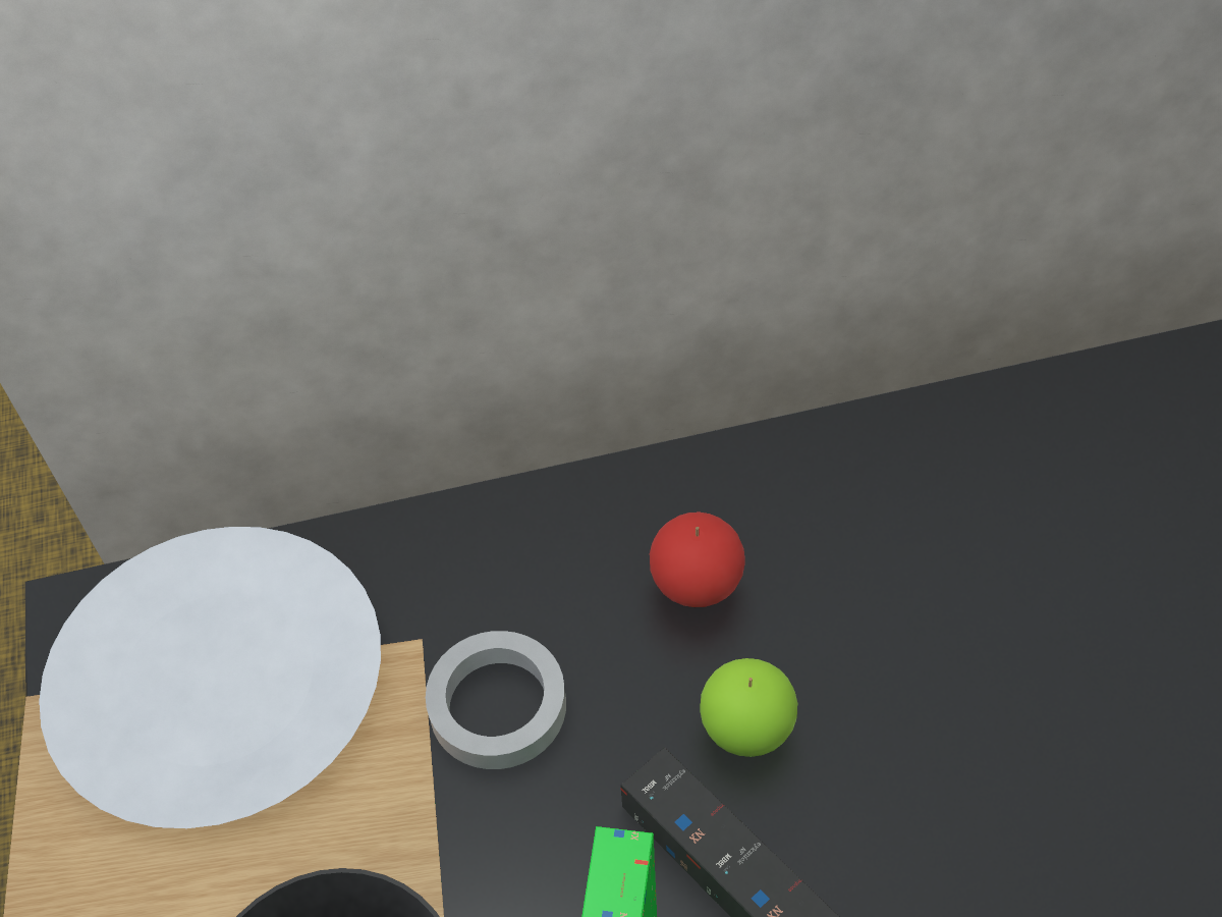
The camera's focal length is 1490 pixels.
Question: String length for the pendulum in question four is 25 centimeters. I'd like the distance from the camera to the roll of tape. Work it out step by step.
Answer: Real span ≈ 10.5 cm
Edge pixels: (428, 711), (564, 688)
Span in the image = √((564 − 428)² + (711 − 688)²) = 138 px
Depth = focal length × real span / span in the image = 1490 × 10.5 / 138 = 113.4 cm
